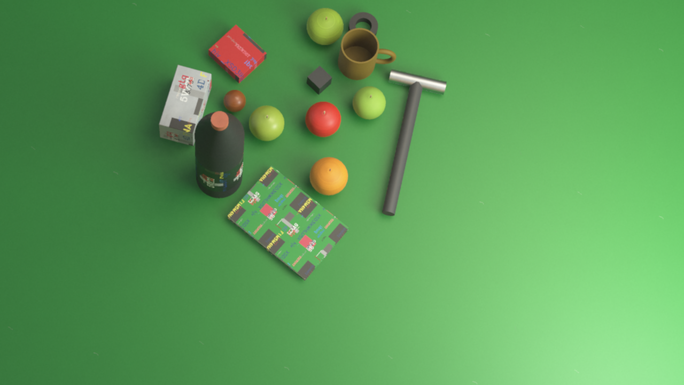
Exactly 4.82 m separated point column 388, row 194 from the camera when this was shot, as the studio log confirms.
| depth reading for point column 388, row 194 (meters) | 4.82 |
